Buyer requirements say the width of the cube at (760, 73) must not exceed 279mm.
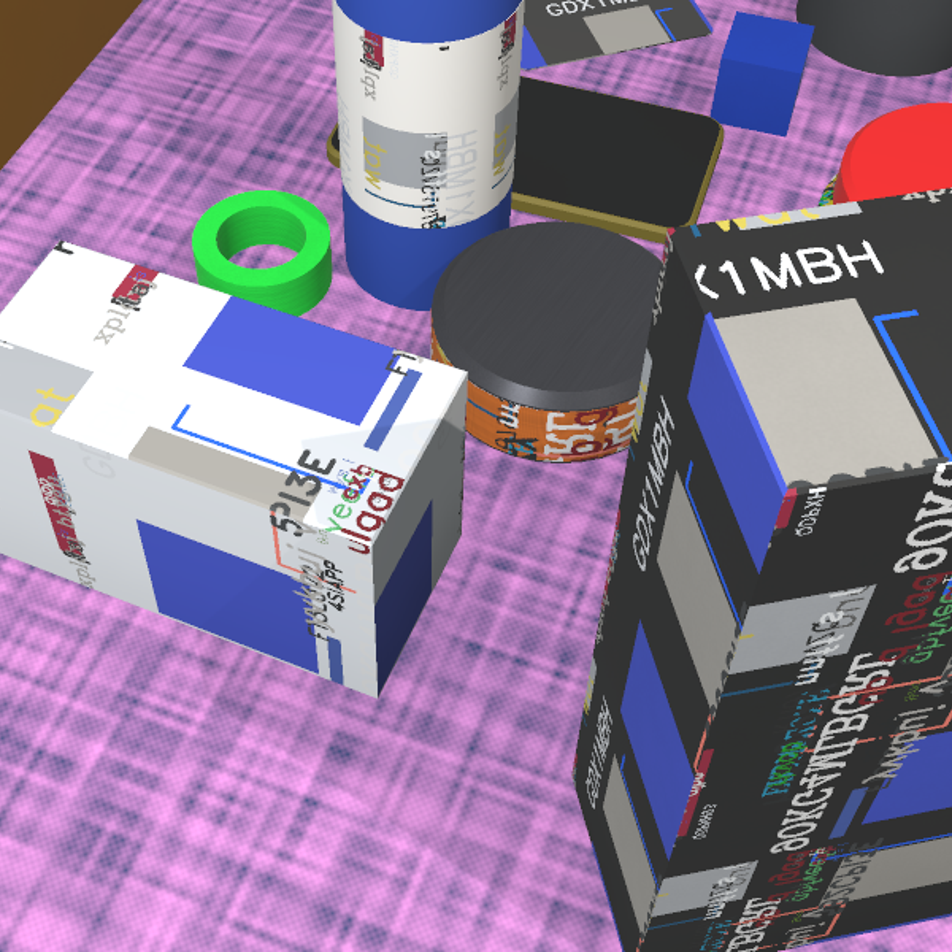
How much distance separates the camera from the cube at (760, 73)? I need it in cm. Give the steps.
Actual size ≈ 3.1 cm
Endpoints: (721, 63), (799, 83)
Size in the image = √((799 - 721)² + (83 - 63)²) = 81 px
Focal length ≈ 1540 px
Depth = focal length · actual size / size in the image = 1540 · 3.1 / 81 = 58.9 cm
